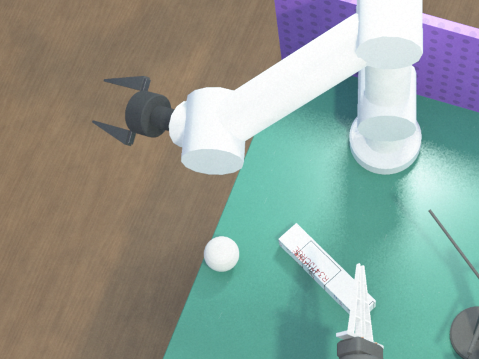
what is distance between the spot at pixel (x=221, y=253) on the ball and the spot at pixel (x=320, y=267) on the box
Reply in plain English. My estimate is 0.19 metres.
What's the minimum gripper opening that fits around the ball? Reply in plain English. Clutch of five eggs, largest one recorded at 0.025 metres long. I'd put it at 0.07 metres.
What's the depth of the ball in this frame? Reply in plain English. Roughly 2.18 metres from the viewpoint.
